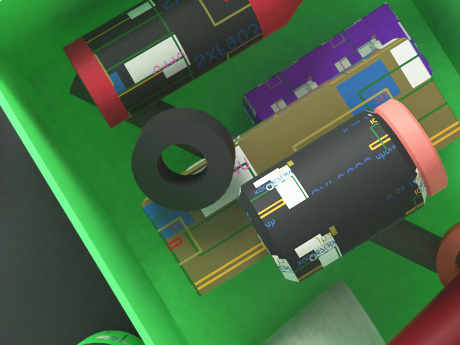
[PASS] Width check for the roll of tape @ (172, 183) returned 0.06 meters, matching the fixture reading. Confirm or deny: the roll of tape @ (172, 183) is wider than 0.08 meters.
no
